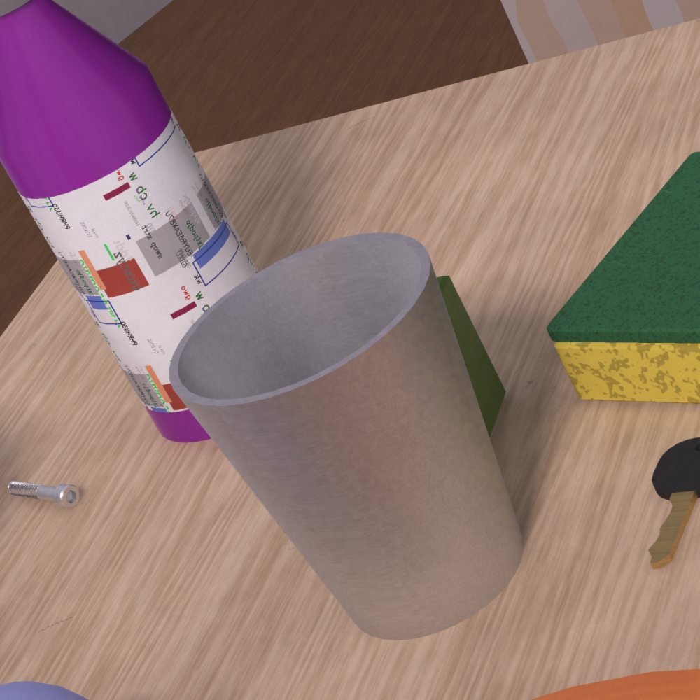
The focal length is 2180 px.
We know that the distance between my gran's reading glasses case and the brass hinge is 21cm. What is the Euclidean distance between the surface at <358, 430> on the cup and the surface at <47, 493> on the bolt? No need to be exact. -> 25cm.
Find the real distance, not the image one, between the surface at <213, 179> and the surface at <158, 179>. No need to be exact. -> 26cm.
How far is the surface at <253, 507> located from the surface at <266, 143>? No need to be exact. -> 32cm.
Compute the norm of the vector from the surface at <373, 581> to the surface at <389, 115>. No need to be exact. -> 41cm.
